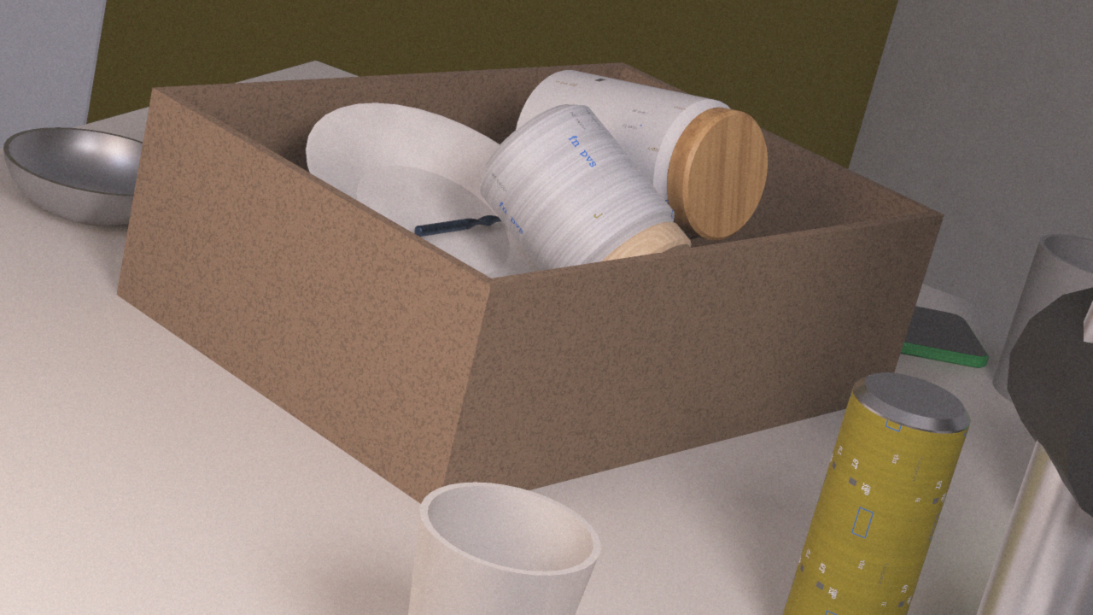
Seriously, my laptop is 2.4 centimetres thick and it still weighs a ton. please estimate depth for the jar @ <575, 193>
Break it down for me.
Real size ≈ 7.1 cm
Endpoints: (525, 249), (634, 163)
Size in pixels = √((634 - 525)² + (249 - 163)²) = 139 px
Focal length ≈ 2210 px
Depth = focal length × real size / size in pixels = 2210 × 7.1 / 139 = 112.9 cm
